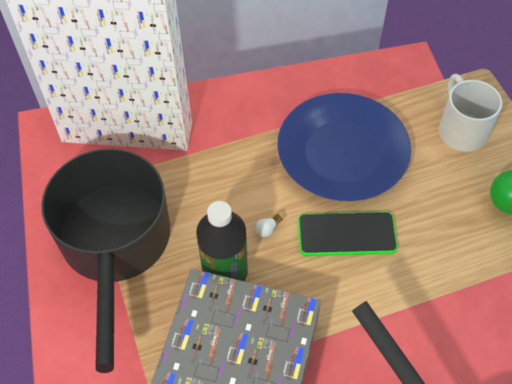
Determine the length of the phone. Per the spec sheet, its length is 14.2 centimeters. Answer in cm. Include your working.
True span = 14.2 cm (given)
Answer: 14.2 cm
